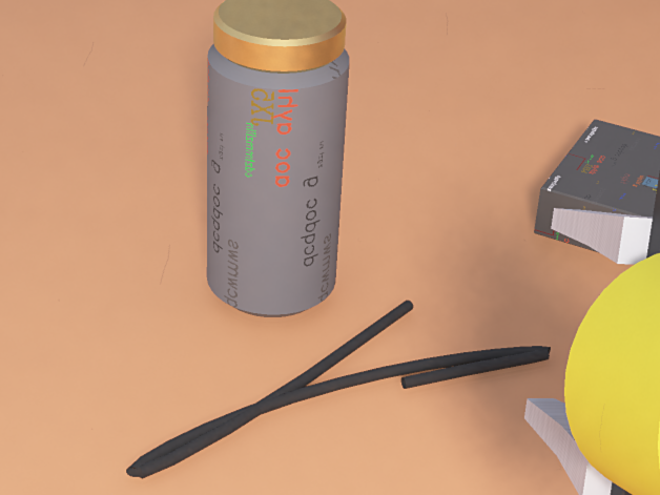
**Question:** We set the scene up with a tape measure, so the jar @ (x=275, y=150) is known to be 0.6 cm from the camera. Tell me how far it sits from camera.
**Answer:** Roughly 0.6 meters. The 0.6 cm figure must have the wrong number or unit.

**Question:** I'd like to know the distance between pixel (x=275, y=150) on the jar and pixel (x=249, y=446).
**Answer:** 0.122 meters

